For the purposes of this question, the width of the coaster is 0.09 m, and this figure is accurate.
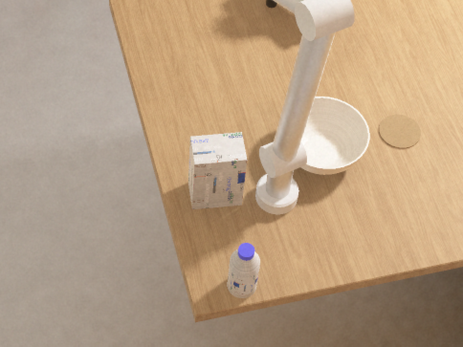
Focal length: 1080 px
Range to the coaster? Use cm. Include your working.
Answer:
Real size ≈ 9.0 cm (your figure)
Opposite edges: (379, 131), (420, 131)
Size in pixels = 420 - 379 = 41 px
Depth = focal length × real size / size in pixels = 1080 × 9.0 / 41 = 237.1 cm
